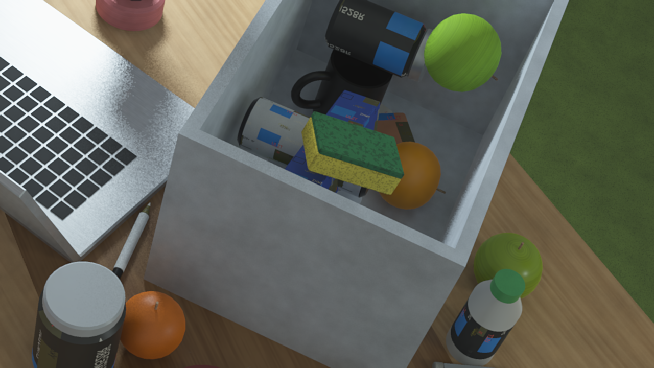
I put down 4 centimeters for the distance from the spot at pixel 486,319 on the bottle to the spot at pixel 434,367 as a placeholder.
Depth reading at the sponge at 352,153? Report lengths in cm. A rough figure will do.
114
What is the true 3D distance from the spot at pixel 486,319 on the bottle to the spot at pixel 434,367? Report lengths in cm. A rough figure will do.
8
